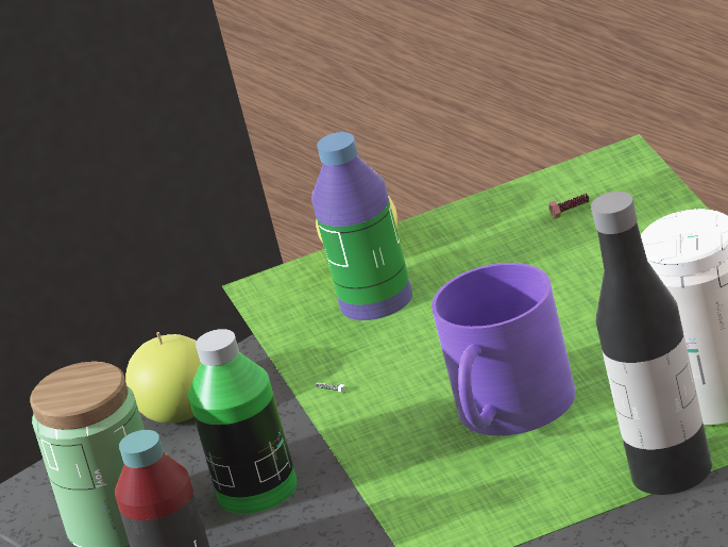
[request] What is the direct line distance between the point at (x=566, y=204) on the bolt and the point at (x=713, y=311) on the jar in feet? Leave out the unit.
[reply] 1.3
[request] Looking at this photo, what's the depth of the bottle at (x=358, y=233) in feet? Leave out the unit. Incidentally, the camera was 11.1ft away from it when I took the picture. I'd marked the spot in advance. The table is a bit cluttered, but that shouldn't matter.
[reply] 11.1
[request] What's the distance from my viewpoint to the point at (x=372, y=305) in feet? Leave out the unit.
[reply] 11.2
